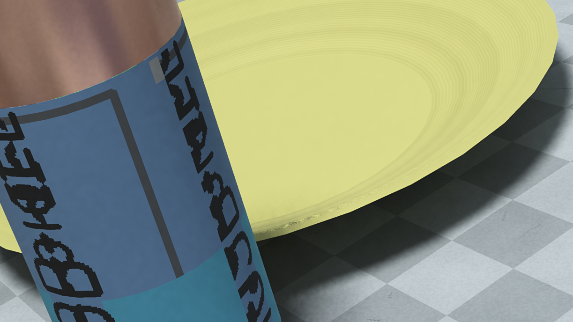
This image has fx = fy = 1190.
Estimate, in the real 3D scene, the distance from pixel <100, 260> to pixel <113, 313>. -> 13 millimeters
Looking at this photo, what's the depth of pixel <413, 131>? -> 368 millimeters
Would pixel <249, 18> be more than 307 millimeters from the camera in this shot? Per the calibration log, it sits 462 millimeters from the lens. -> yes
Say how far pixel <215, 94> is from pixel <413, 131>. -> 93 millimeters
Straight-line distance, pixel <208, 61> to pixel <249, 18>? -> 25 millimeters
